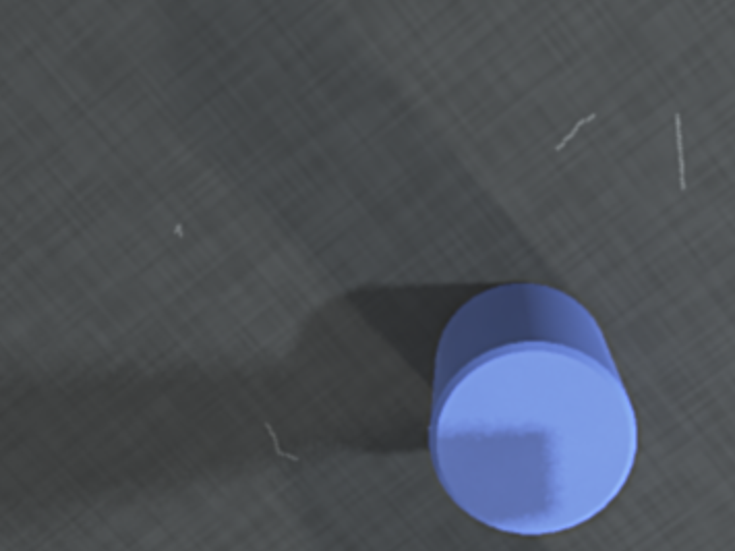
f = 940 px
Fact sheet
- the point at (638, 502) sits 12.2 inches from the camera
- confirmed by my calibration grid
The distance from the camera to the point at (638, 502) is 12.2 inches.
